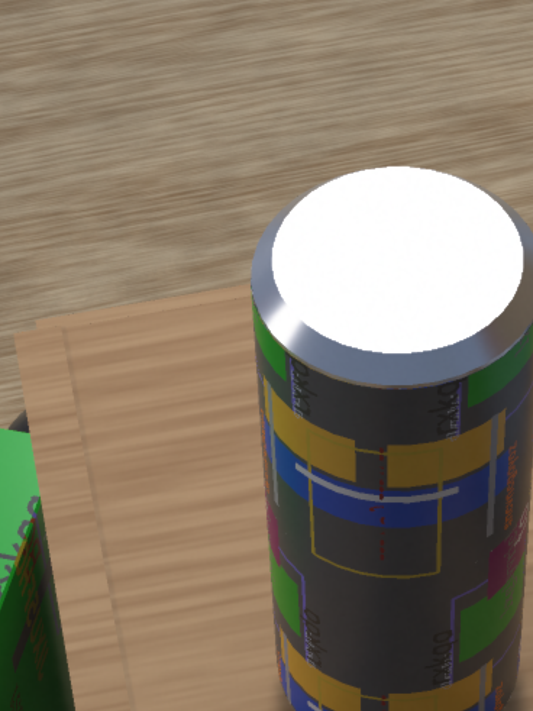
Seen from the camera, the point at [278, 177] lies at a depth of 190.8 centimetres.
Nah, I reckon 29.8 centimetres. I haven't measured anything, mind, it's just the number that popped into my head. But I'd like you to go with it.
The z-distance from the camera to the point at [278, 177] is 190.8 centimetres.
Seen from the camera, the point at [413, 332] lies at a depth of 43.1 centimetres.
